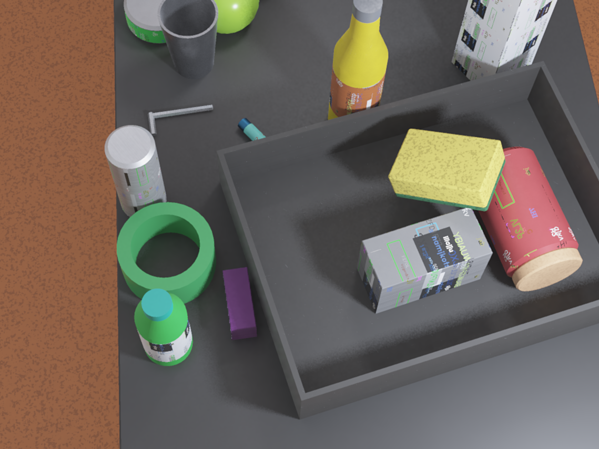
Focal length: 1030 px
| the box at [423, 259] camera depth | 110 centimeters |
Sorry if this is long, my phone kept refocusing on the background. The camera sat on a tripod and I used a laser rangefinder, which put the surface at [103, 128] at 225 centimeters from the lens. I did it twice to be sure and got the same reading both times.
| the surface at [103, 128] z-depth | 225 centimeters |
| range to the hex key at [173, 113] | 125 centimeters |
